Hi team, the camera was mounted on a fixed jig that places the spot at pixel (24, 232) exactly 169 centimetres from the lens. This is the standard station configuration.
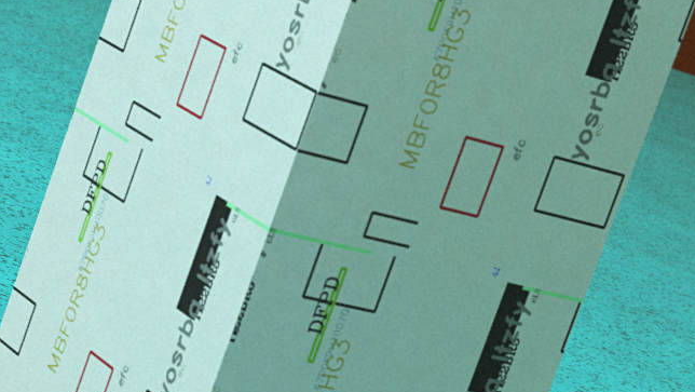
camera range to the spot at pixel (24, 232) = 169 centimetres.
